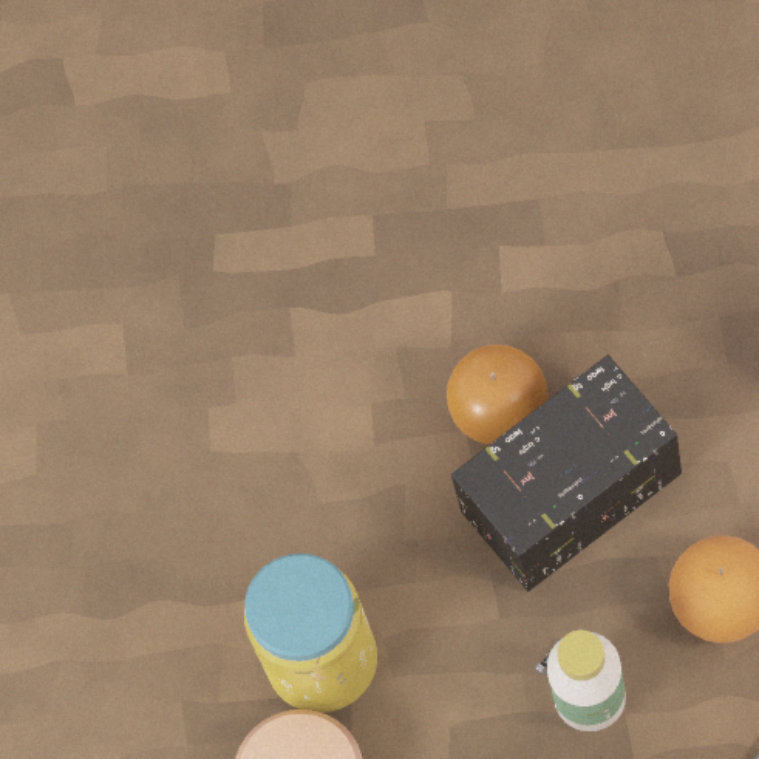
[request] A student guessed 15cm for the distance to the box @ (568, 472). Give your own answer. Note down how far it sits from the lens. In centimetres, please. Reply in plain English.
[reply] The depth of the box @ (568, 472) is 268cm.
